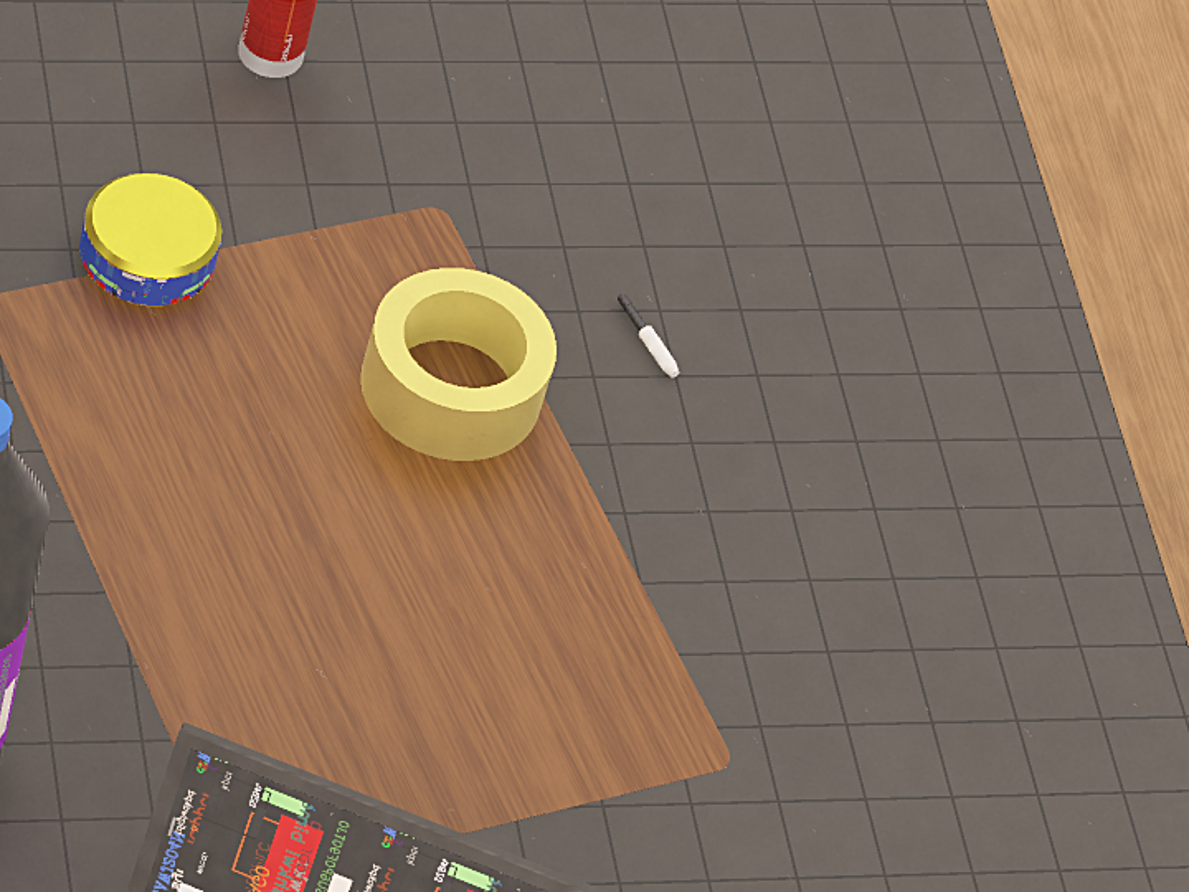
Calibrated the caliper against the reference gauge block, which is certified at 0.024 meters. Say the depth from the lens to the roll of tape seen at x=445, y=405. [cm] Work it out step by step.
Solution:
Real size ≈ 11.0 cm
Opposite edges: (370, 337), (546, 391)
Size in the image = √((546 - 370)² + (391 - 337)²) = 184 px
Focal length ≈ 4990 px
Distance = focal length × real size / size in the image = 4990 × 11.0 / 184 = 298.3 cm
